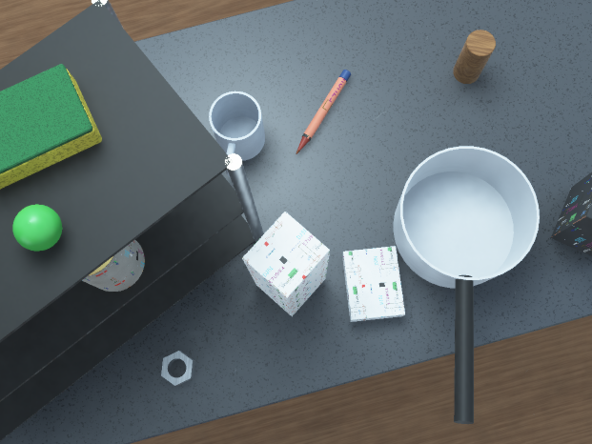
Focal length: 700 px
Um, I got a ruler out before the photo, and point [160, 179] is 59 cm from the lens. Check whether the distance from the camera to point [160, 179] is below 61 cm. Yes
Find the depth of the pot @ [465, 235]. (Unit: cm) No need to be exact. 90
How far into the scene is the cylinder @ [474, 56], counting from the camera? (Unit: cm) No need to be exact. 87
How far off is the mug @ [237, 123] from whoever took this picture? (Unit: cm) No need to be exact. 94
